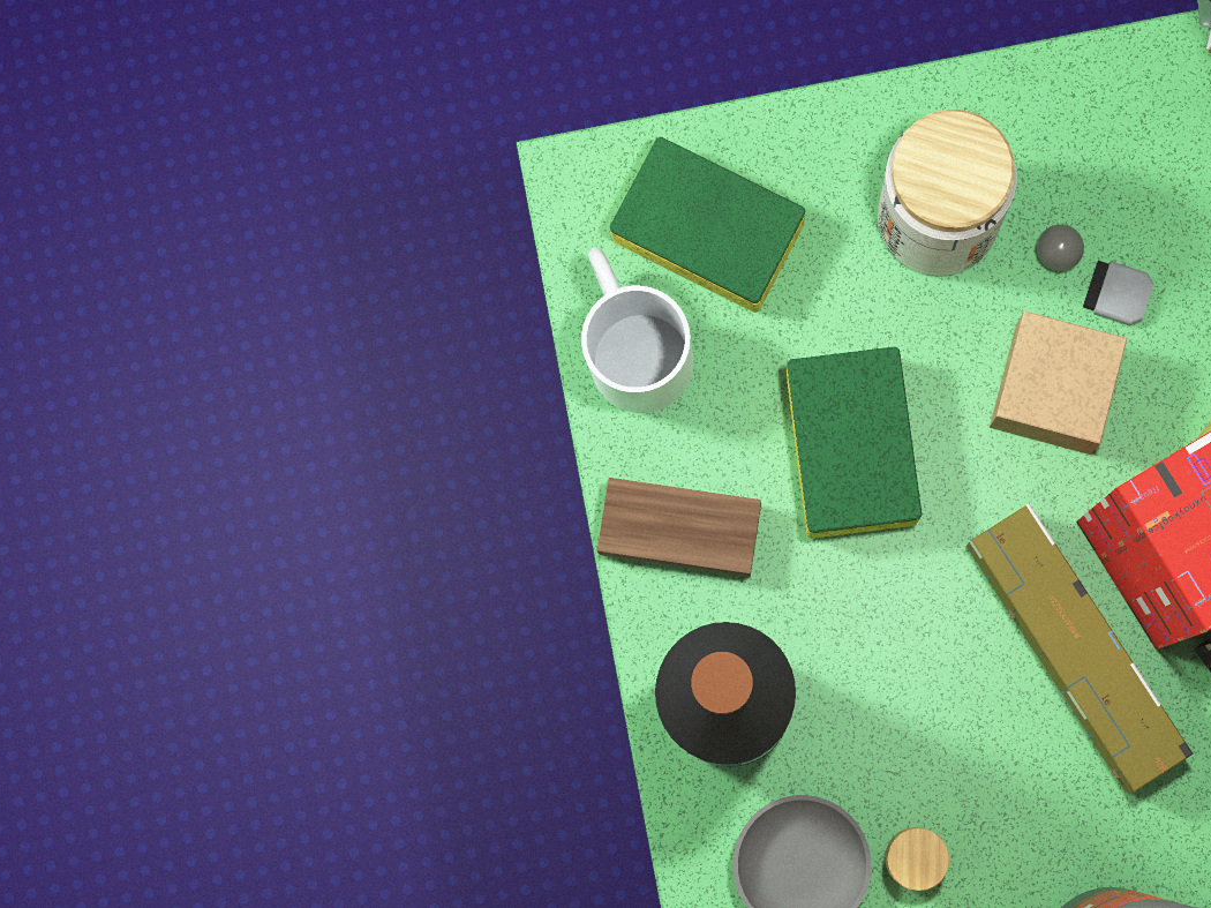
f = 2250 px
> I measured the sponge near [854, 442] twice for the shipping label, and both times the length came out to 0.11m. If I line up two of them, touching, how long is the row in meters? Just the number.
0.22
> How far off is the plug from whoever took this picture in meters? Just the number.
1.41
